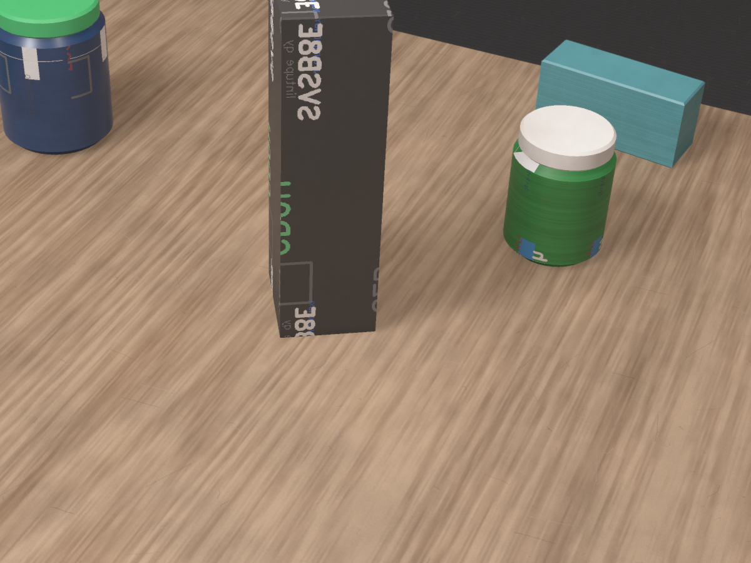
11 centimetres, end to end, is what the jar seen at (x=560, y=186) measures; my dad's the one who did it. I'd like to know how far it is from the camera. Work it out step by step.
Actual size = 11.0 cm, as given
Endpoints: (546, 265), (572, 106)
Size in the image = sqrt((572 - 546)^2 + (265 - 106)^2) = 161 px
Focal length: about 1400 px
Depth = focal length * actual size / size in the image = 1400 * 11.0 / 161 = 95.7 cm
